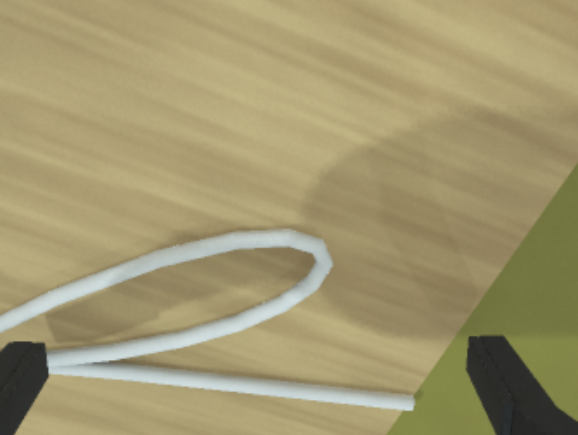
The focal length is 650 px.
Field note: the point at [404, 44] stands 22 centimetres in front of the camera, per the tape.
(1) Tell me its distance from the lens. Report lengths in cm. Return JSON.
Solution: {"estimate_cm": 22}
